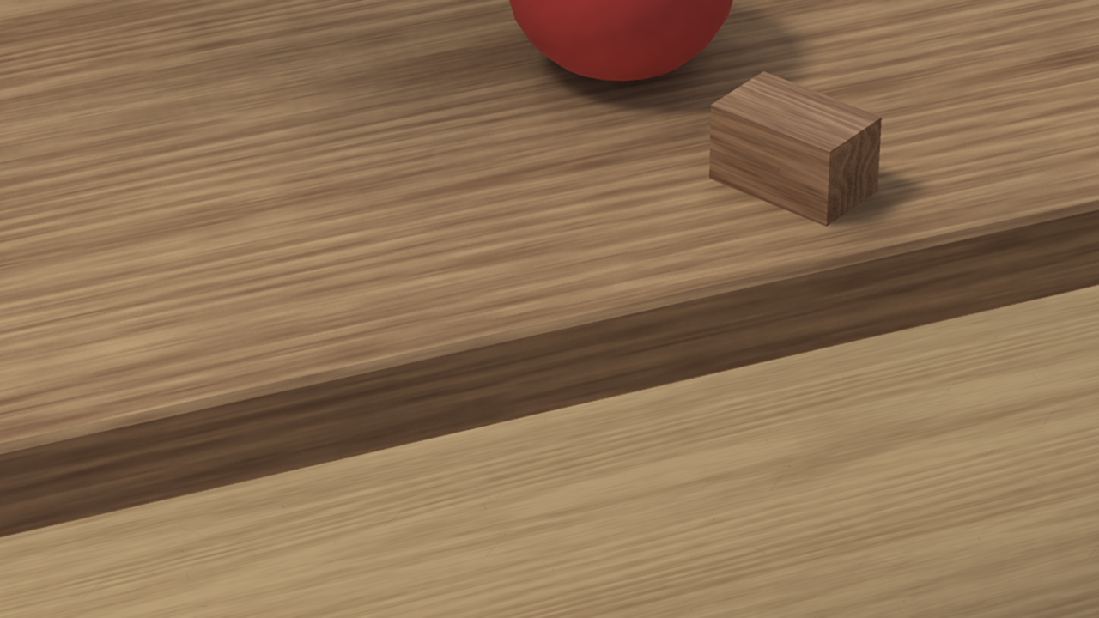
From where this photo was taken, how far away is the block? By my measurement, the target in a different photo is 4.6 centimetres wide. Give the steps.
Actual size ≈ 3.5 cm
Edge pixels: (772, 203), (815, 92)
Apparent size = sqrt((815 - 772)^2 + (203 - 92)^2) = 119 px
Focal length ≈ 3750 px
Depth = focal length * actual size / apparent size = 3750 * 3.5 / 119 = 110.3 cm
